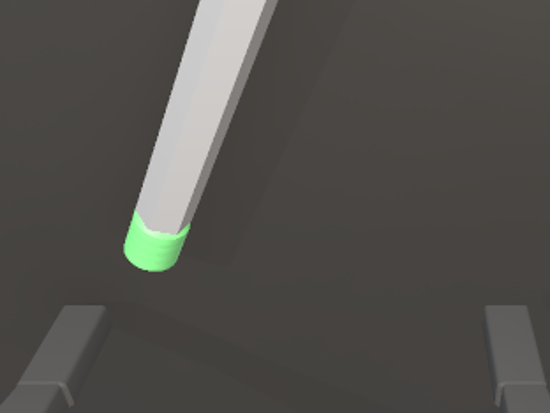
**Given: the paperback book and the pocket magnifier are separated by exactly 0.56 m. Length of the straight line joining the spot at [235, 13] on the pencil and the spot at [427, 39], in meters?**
0.036 m.

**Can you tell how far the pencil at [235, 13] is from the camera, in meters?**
0.098 m.

